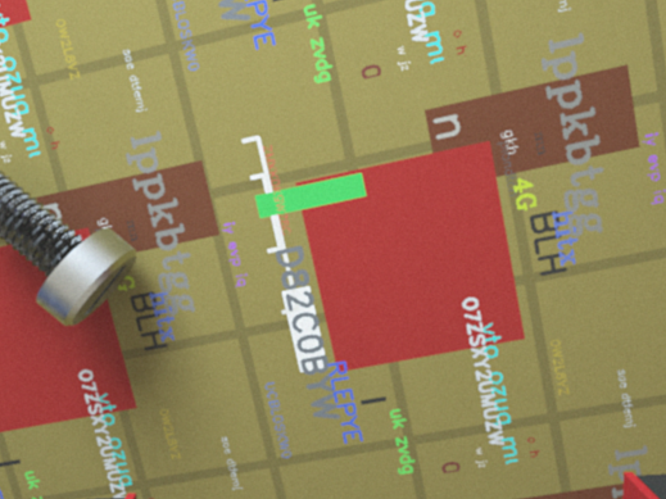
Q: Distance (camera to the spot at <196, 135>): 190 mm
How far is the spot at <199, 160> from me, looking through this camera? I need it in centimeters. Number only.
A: 19.2
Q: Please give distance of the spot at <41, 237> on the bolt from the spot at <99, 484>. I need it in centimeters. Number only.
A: 9.8
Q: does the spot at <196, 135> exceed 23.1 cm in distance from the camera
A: No
